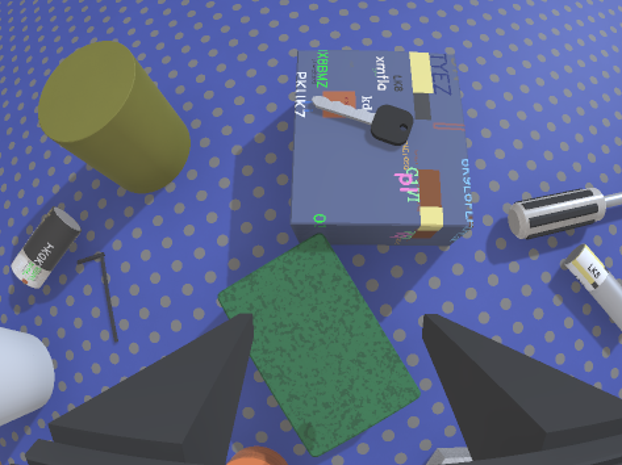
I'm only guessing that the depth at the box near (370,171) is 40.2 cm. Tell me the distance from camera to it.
19.8 cm
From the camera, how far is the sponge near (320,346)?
19.5 cm
